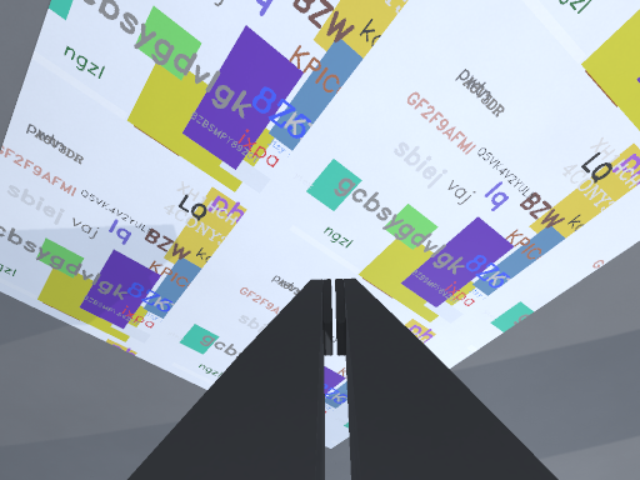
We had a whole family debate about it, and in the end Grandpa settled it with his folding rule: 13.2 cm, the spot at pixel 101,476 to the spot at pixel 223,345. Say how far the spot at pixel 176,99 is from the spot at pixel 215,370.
10.8 cm.
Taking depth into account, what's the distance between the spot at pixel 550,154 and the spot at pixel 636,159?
2.4 cm.
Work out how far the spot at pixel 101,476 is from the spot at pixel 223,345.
13.2 cm.
